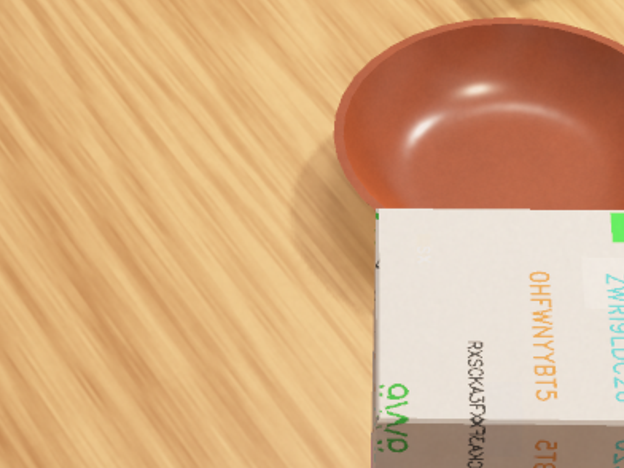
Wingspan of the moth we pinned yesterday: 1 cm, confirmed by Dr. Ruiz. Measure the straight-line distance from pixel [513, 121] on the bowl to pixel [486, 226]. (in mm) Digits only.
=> 222
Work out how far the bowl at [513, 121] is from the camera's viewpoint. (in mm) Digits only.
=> 959
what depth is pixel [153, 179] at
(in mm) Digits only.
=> 946
